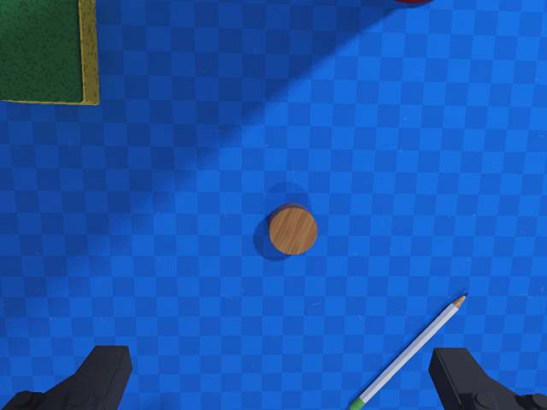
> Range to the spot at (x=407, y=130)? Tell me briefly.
The distance from the camera to the spot at (x=407, y=130) is 0.31 m.
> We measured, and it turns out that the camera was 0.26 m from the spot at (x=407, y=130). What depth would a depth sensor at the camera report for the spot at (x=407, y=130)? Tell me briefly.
The range from the camera to the spot at (x=407, y=130) is 0.26 m.
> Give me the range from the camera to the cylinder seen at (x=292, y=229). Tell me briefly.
Seen from the camera, the cylinder seen at (x=292, y=229) lies at a depth of 0.25 m.
